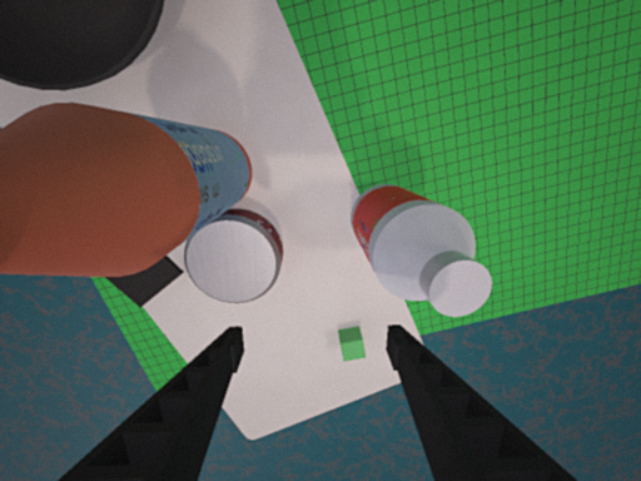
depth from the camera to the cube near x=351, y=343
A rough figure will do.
Approximately 11 in.

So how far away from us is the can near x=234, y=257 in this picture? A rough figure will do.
Approximately 10 in.

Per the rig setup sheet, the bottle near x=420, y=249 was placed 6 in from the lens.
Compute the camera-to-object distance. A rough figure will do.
6 in.

